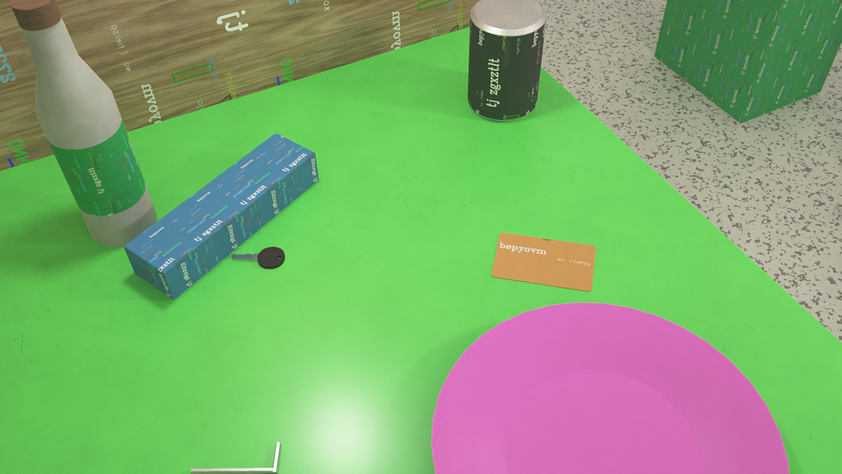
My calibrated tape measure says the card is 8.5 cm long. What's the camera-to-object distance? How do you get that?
Real span ≈ 8.5 cm (as stated)
Endpoints: (496, 254), (593, 268)
Span in pixels = √((593 − 496)² + (268 − 254)²) = 98 px
Focal length ≈ 800 px
Depth = focal length × real span ÷ span in pixels = 800 × 8.5 ÷ 98 = 69.4 cm
